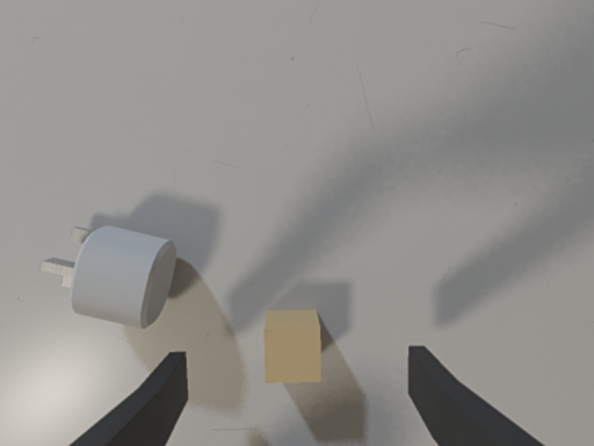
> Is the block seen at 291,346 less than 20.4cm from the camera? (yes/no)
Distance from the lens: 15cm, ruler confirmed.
yes
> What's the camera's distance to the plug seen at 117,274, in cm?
13.6
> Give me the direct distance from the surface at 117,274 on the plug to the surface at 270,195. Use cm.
6.7
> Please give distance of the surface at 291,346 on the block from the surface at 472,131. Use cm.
11.7
